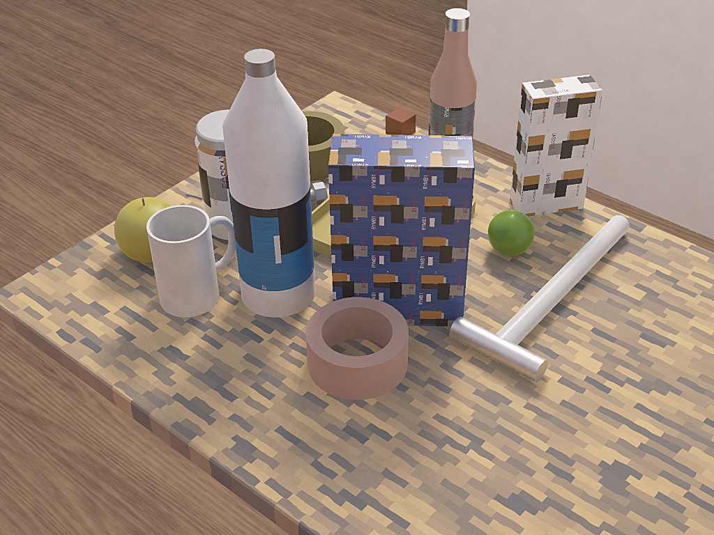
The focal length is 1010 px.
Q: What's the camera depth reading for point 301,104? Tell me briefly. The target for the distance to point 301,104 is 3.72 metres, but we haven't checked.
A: 3.34 metres from the camera.
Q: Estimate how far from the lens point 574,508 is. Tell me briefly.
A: I'd say 0.96 metres.
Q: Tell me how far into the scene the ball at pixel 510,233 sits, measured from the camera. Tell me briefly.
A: Its depth is about 1.21 metres.
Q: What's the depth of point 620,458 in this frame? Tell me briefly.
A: Close to 1 metre.
